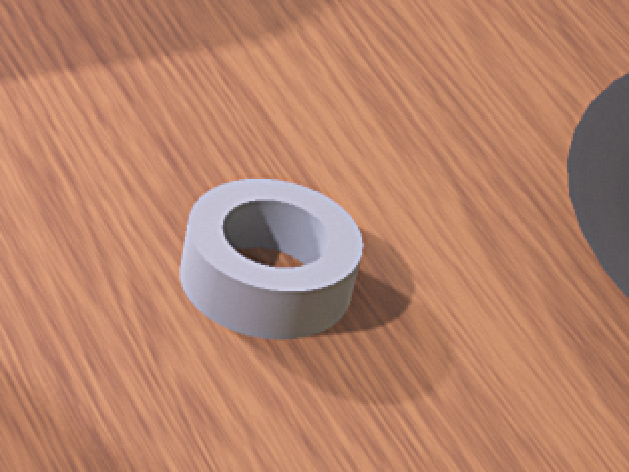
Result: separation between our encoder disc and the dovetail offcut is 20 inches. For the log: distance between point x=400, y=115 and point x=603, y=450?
My estimate is 6.4 inches.
